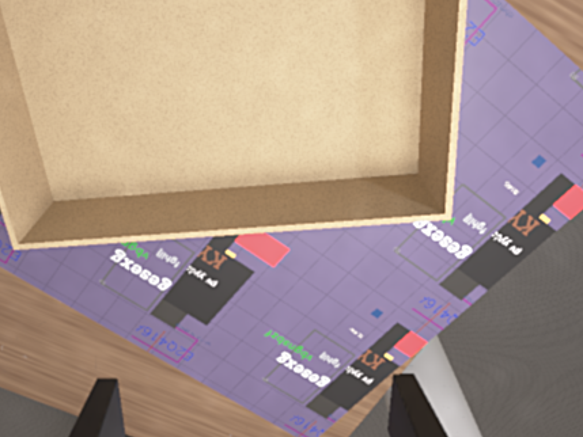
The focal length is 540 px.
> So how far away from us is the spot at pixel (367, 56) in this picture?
about 409 millimetres
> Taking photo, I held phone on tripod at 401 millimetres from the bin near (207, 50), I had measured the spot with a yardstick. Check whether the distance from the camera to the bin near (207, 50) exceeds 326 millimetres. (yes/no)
yes
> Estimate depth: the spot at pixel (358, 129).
about 435 millimetres
